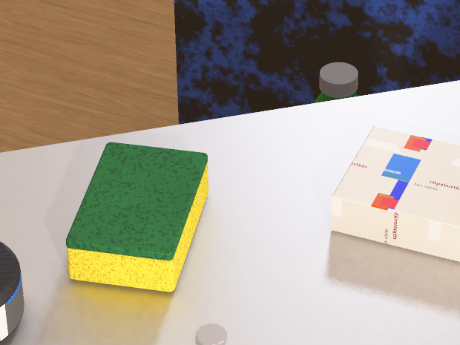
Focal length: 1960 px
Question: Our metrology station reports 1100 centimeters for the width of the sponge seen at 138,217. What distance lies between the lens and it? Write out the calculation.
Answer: 1100 centimeters can't be right, so I'll go by the picture.
Physical span: about 7.6 cm
Endpoints: (80, 208), (197, 223)
Span in pixels = sqrt((197 - 80)^2 + (223 - 208)^2) = 118 px
Distance from the camera = focal length * physical span / span in pixels = 1960 * 7.6 / 118 = 126.2 cm
